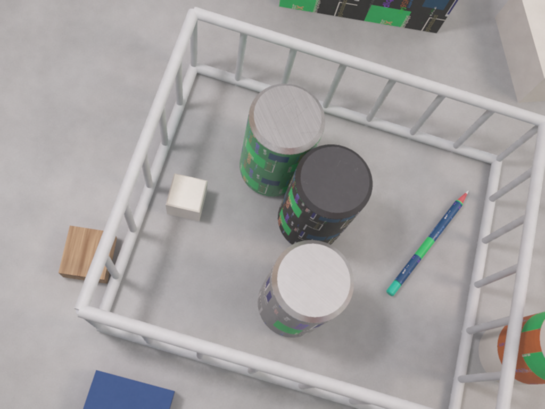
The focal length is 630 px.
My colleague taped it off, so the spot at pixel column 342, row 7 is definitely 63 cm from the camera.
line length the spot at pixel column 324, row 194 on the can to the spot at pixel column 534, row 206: 17.1 cm.
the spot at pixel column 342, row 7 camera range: 63 cm.
